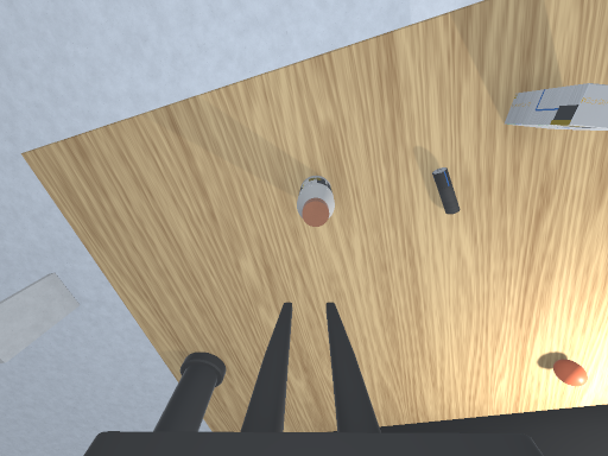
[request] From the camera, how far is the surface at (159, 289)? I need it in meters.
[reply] approx. 0.444 m
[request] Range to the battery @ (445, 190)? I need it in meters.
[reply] approx. 0.33 m
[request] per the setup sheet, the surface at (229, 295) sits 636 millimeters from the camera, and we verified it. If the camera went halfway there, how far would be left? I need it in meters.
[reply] 0.318 m
